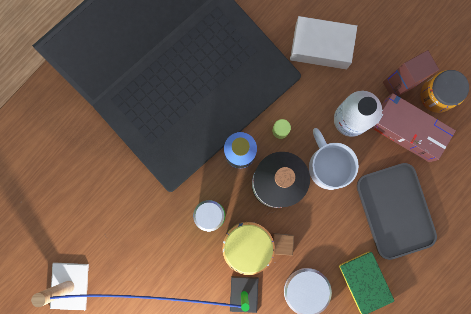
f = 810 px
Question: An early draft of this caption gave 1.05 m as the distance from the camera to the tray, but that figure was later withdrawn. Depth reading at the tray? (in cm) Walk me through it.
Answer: Real size ≈ 11.6 cm
Endpoints: (367, 221), (426, 201)
Size in the image = √((426 - 367)² + (221 - 201)²) = 62 px
Distance from the camera = focal length × real size / size in the image = 810 × 11.6 / 62 = 151.5 cm
